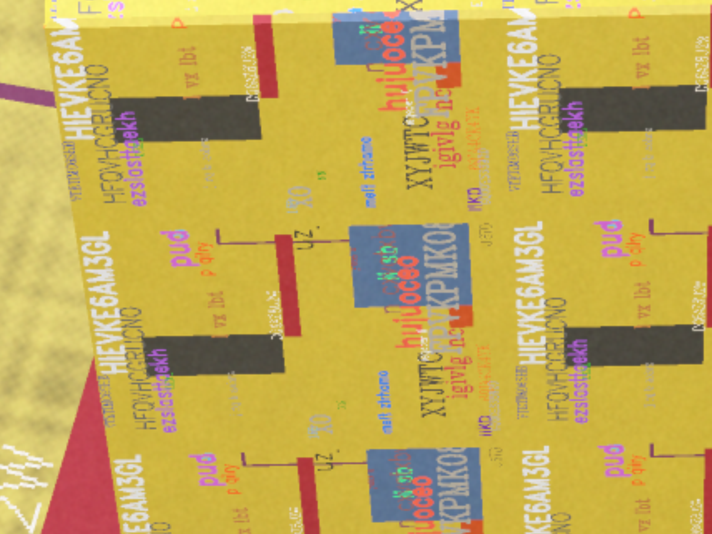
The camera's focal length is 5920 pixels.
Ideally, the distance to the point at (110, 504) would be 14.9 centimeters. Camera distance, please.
about 98.4 centimeters
